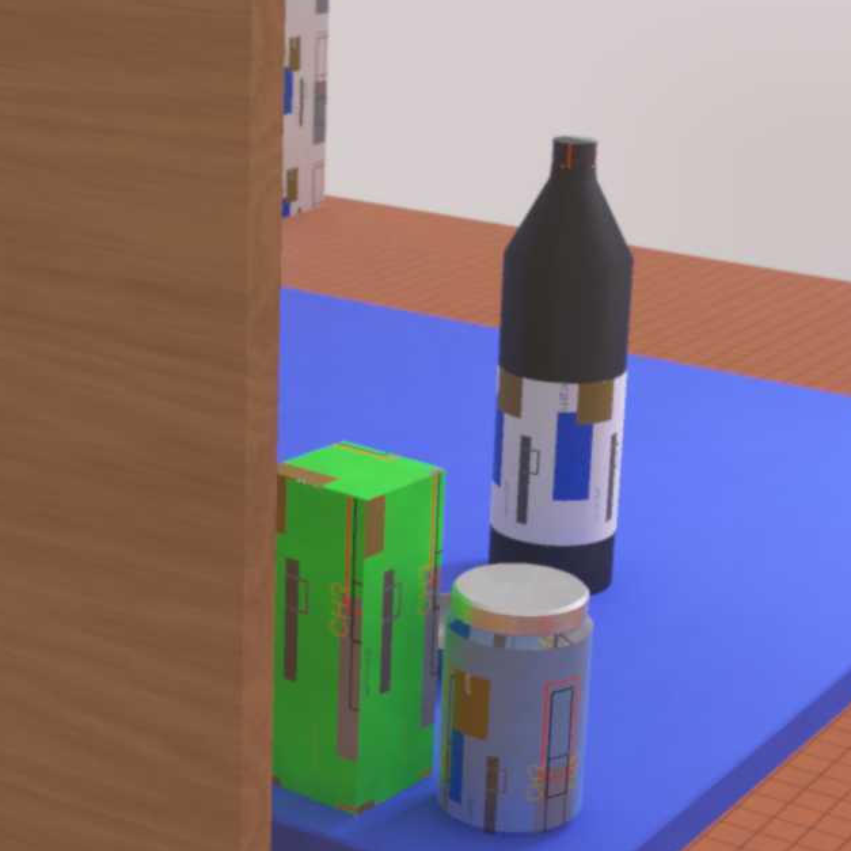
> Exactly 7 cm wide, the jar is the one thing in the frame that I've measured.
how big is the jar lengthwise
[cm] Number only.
13
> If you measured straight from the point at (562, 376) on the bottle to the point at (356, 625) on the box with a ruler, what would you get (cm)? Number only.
32
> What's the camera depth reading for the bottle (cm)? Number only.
136
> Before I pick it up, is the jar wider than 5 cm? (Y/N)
Y
